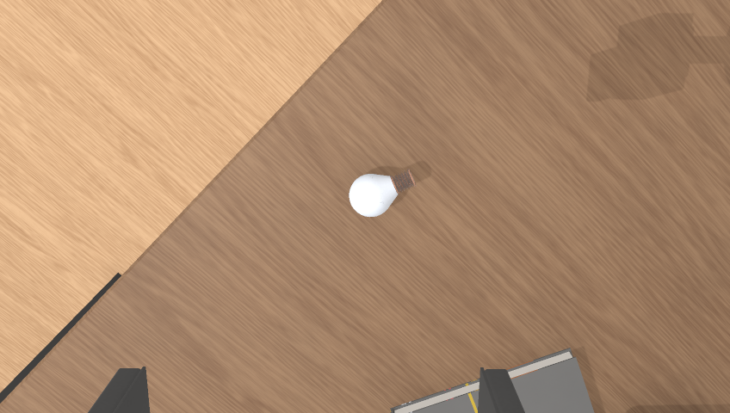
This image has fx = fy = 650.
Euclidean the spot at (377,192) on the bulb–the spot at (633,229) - 0.166 m.
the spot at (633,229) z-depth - 0.406 m.
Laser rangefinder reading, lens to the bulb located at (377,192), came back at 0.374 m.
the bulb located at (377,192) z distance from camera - 0.374 m.
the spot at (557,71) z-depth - 0.379 m.
